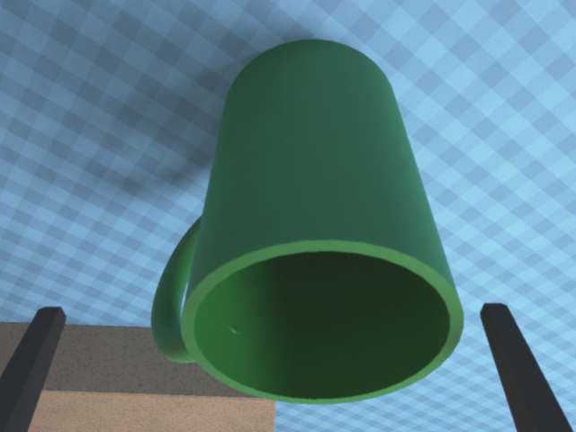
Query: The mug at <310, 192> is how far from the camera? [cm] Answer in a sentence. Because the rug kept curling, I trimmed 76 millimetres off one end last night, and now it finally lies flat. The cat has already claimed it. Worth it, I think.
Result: The distance from the camera to the mug at <310, 192> is 10.3 centimeters.
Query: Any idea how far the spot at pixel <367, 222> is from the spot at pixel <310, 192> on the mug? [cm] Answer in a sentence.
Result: The vector from the spot at pixel <310, 192> on the mug to the spot at pixel <367, 222> has a length of 1.4 centimeters.
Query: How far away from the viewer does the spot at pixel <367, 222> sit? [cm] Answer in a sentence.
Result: In camera coordinates, the spot at pixel <367, 222> has a depth of 9.7 centimeters.
